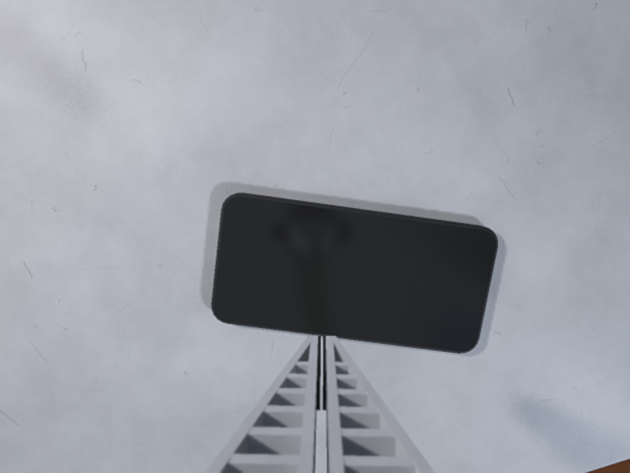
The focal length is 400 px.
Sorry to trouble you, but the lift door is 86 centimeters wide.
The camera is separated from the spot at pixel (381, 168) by 22.8 centimeters.
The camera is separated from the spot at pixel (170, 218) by 23.1 centimeters.
